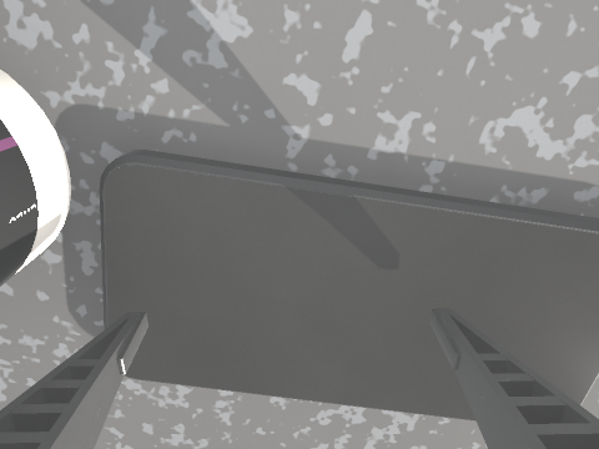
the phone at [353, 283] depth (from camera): 4.3 inches
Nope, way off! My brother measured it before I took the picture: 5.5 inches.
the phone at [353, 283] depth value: 5.5 inches
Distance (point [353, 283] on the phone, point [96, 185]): 3.6 inches
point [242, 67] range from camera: 4.8 inches
